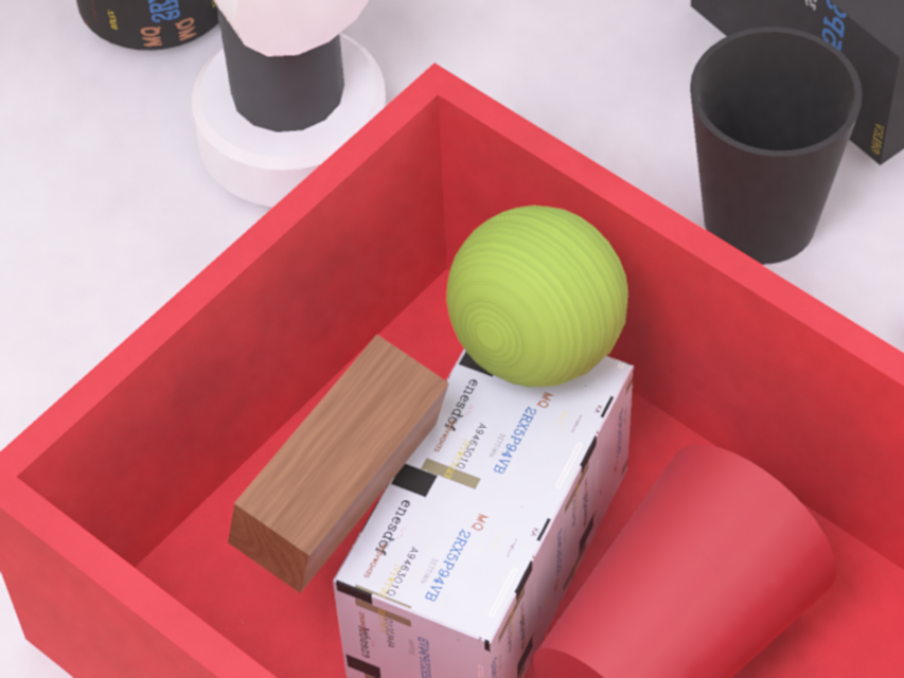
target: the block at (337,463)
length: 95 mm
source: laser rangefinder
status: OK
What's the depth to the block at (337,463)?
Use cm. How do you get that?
True size: about 9.5 cm (from the question)
Endpoints: (256, 561), (417, 362)
Size in pixels = sqrt((417 - 256)^2 + (561 - 362)^2) = 256 px
Focal length: about 2380 px
Depth = focal length * true size / size in pixels = 2380 * 9.5 / 256 = 88.3 cm
